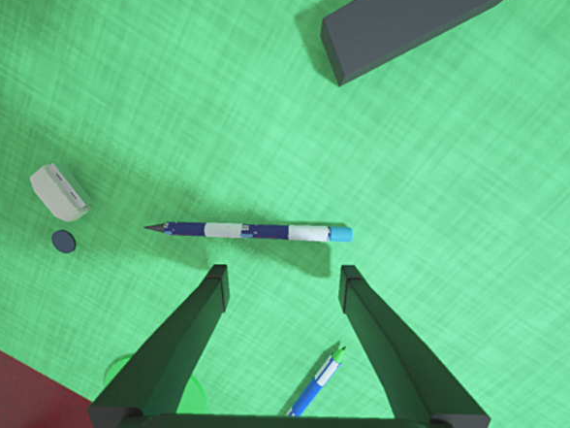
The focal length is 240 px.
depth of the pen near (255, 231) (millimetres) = 163
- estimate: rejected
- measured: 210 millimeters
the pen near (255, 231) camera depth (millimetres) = 210
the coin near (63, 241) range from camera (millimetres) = 239
